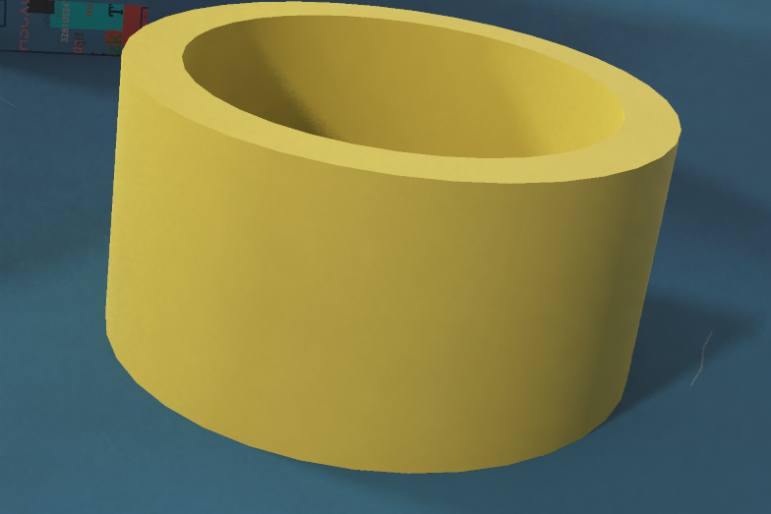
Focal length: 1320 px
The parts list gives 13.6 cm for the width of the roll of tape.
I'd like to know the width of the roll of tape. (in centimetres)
13.6 cm
